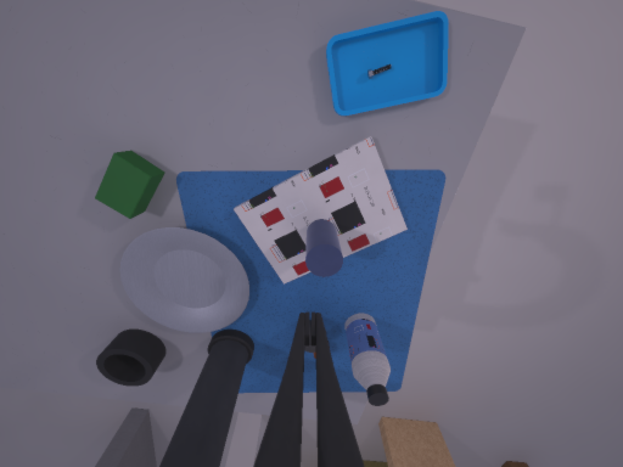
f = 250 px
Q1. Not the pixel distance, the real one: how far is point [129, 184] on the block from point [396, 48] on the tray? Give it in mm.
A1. 390 mm

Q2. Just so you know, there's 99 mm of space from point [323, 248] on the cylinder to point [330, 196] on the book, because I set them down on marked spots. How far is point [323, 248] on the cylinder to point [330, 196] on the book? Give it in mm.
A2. 99 mm

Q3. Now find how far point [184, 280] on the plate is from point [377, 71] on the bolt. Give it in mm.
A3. 443 mm

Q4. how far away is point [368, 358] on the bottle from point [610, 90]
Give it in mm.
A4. 1438 mm

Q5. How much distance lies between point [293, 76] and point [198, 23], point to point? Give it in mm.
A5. 125 mm

